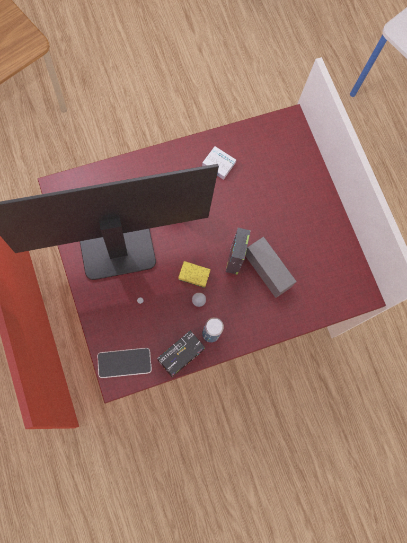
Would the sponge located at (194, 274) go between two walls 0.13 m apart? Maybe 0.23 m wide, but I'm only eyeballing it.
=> Yes.
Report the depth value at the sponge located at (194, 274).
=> 1.77 m.
